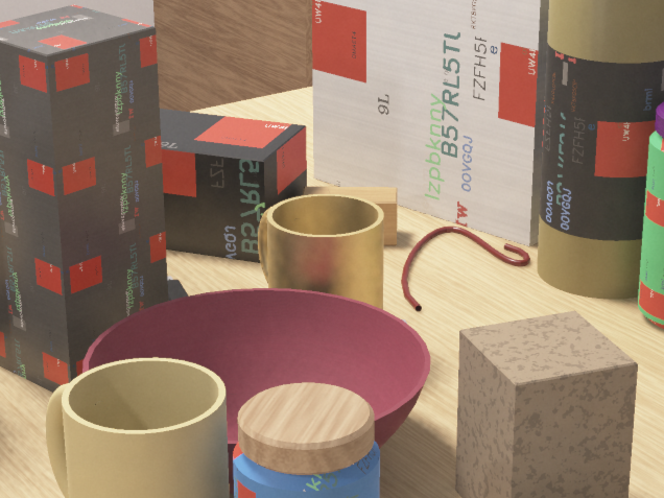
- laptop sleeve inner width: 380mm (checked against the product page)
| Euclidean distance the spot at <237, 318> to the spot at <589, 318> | 233mm |
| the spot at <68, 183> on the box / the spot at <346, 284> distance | 168mm |
